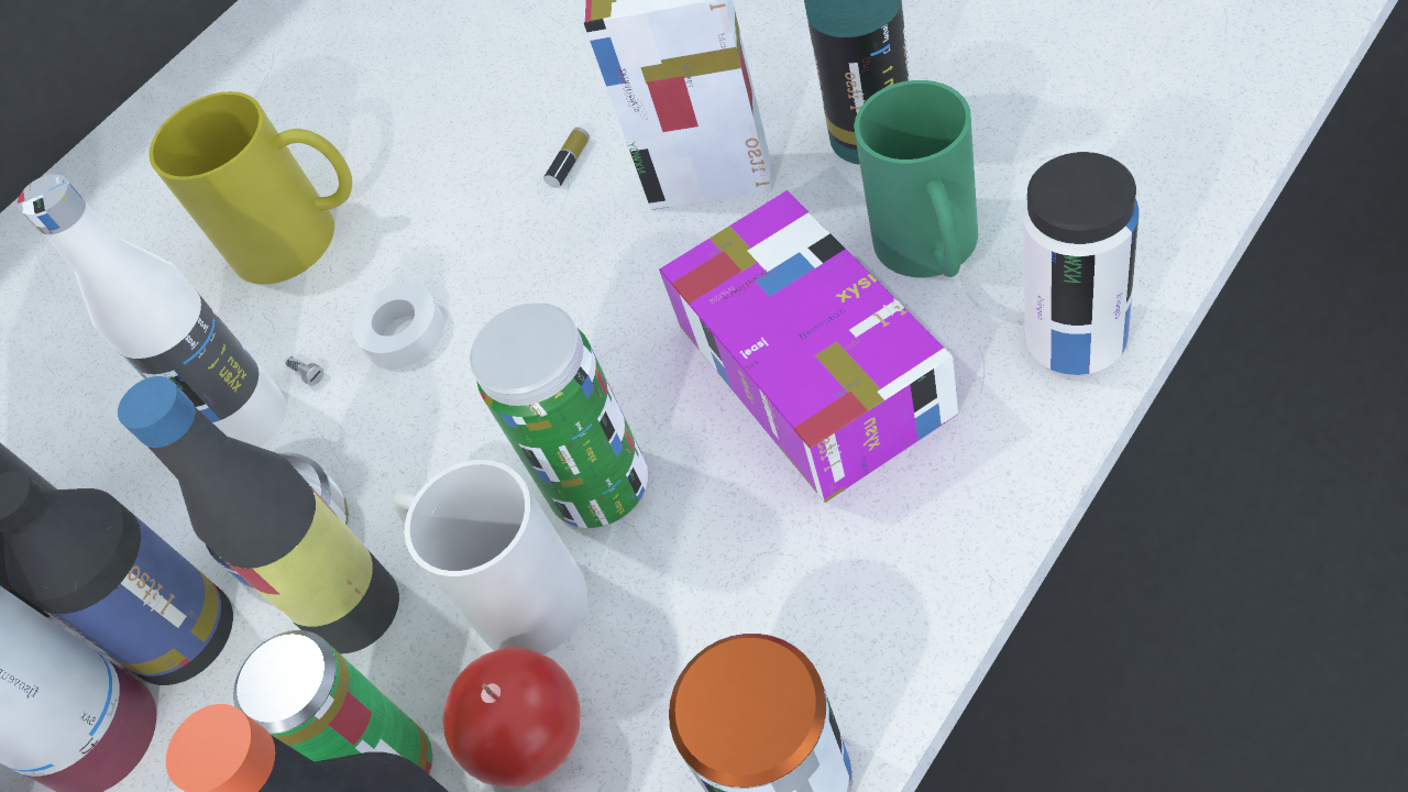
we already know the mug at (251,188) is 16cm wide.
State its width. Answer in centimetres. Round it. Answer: 16cm.
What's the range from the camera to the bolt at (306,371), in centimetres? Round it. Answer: Roughly 105cm.
